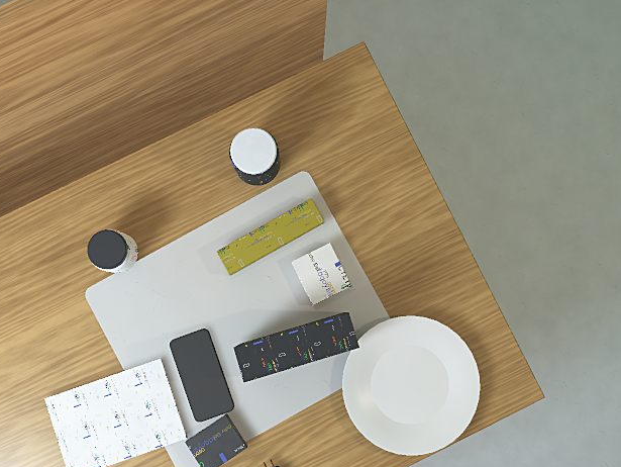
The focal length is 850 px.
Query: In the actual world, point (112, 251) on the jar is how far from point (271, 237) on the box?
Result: It comes to 0.28 m.
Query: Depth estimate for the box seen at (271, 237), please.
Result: Maybe 1.54 m.
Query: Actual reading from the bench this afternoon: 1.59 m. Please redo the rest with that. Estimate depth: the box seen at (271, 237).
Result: It's 1.59 m away.
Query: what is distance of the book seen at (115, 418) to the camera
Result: Depth: 1.58 m.
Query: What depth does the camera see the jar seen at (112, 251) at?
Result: 1.52 m.
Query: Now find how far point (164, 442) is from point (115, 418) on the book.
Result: Straight line: 0.1 m.
